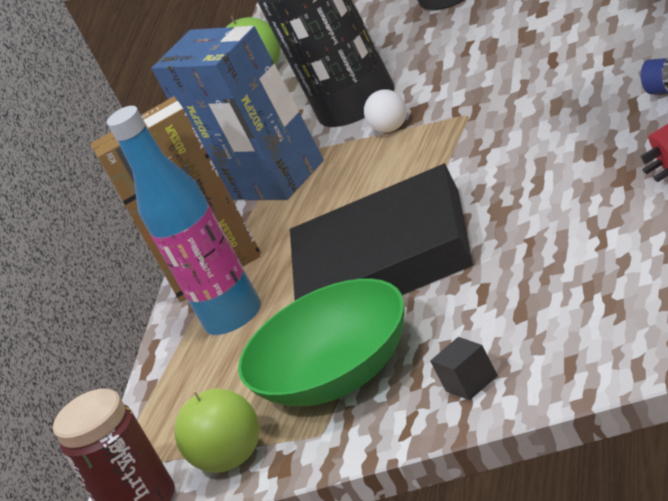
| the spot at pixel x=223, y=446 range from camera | 2.11 m. |
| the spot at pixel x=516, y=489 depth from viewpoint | 3.48 m. |
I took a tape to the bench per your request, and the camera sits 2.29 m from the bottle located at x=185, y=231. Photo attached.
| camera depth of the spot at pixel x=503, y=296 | 2.19 m. |
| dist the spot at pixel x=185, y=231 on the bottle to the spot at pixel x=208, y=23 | 3.07 m. |
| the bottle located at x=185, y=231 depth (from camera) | 2.29 m. |
